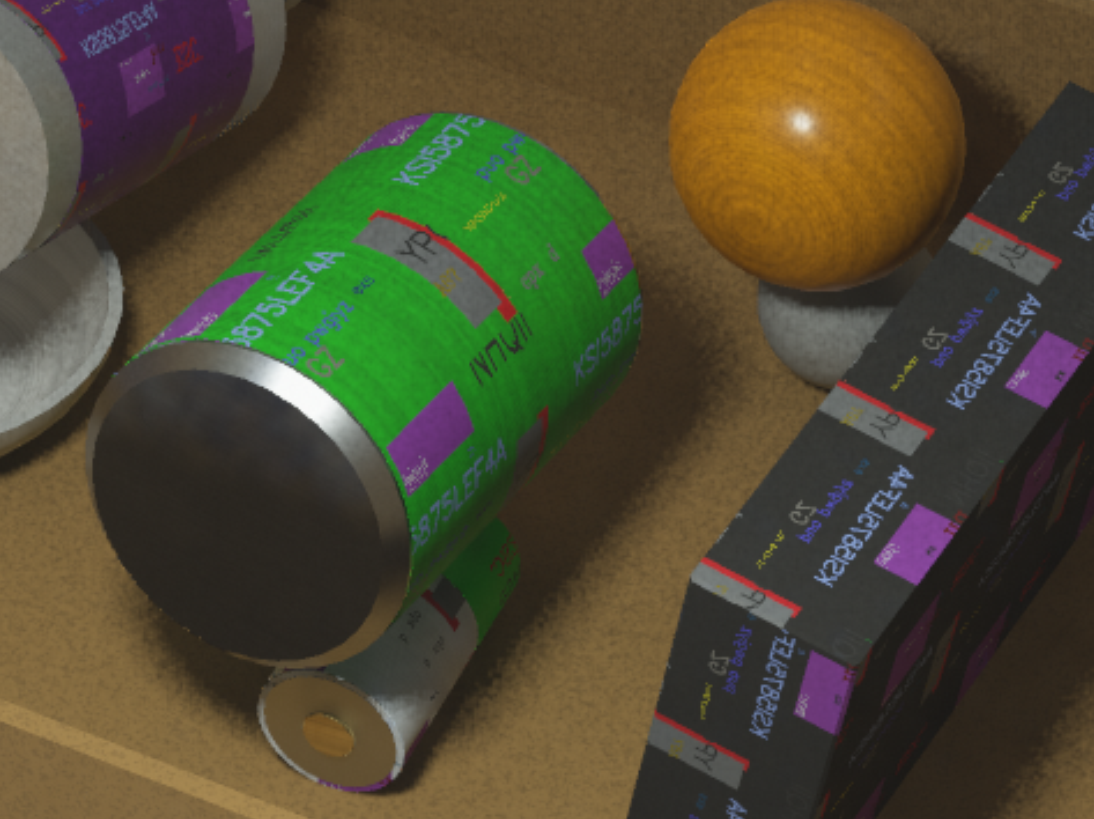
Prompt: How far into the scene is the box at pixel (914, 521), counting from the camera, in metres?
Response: 1.48 m.

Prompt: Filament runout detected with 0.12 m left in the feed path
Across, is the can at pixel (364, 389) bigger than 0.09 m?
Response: No.

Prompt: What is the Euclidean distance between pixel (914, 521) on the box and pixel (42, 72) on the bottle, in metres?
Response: 0.21 m.

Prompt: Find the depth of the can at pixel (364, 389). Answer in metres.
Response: 1.49 m.

